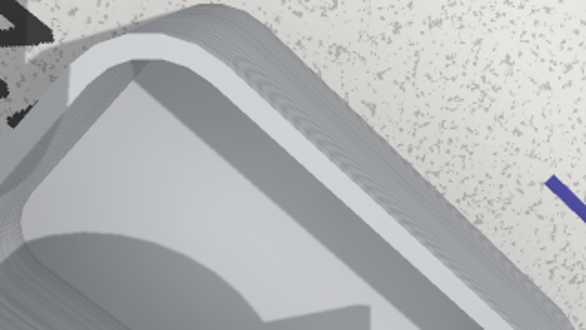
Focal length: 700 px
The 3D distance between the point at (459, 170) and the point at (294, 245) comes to 4 cm.
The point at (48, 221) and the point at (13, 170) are 6 cm apart.
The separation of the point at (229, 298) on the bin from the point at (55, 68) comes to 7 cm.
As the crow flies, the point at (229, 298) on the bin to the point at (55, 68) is 7 cm.
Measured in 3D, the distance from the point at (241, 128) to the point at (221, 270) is 4 cm.
